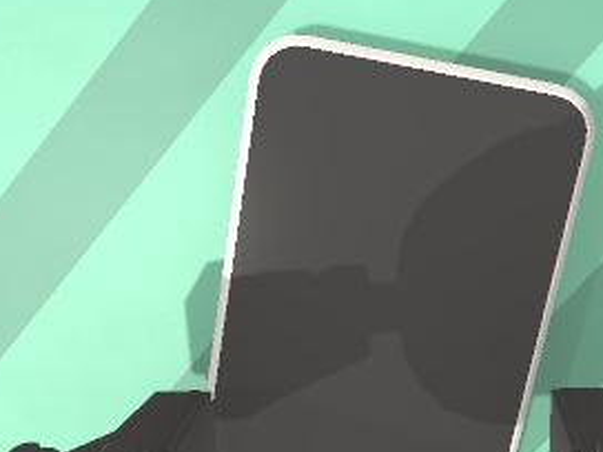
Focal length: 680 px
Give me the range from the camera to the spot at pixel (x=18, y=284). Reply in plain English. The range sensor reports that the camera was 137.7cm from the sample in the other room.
Approximately 15.9cm.
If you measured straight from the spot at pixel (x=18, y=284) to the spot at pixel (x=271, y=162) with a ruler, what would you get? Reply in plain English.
roughly 6.4cm
